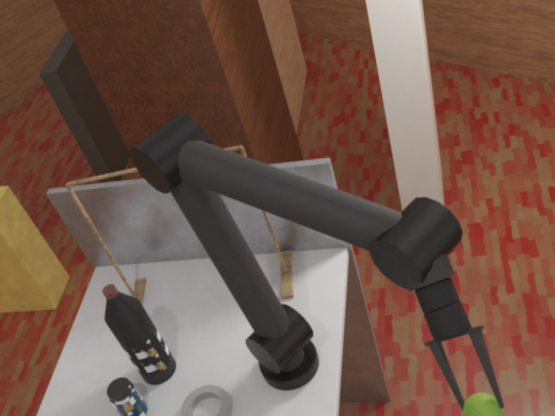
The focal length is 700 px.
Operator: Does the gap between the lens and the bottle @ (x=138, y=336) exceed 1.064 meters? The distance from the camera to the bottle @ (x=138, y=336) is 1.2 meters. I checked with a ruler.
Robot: Yes.
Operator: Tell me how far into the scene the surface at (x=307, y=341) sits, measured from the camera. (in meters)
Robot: 1.192 meters.
